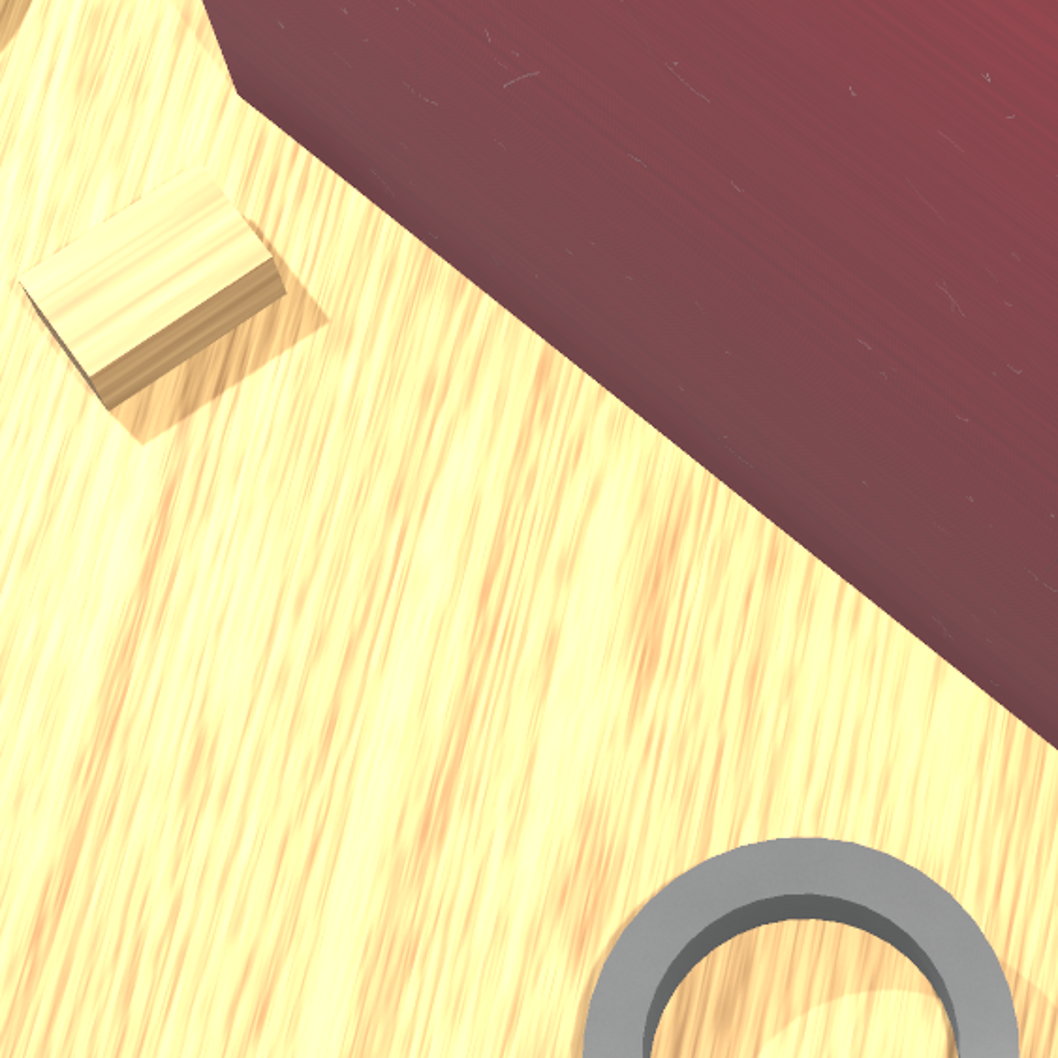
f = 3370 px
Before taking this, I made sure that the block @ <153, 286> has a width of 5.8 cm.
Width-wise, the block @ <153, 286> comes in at 5.8 cm.
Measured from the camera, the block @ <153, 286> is 88.9 cm away.
